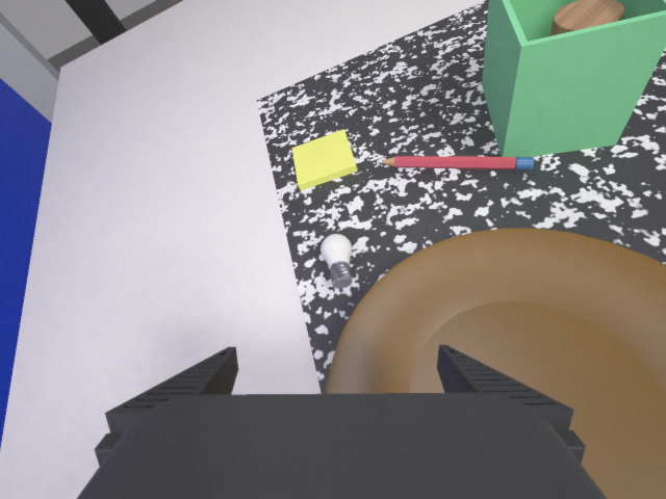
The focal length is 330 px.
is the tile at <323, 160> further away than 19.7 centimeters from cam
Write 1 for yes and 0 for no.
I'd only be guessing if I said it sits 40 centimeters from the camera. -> 1
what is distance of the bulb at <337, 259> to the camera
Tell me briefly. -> About 22.8 centimeters from the camera.
